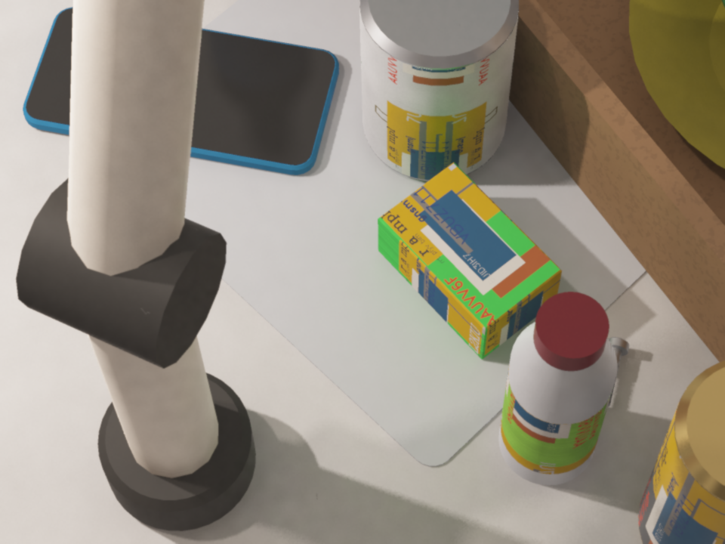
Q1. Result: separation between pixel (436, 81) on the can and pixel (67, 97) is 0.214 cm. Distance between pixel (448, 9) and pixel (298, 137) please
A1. They're about 0.126 meters apart.

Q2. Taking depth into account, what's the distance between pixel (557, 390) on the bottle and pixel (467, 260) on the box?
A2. Around 0.119 meters, point to point.

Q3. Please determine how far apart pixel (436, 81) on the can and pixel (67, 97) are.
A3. About 0.214 meters, going by the photo. Is 0.214 cm a typo?

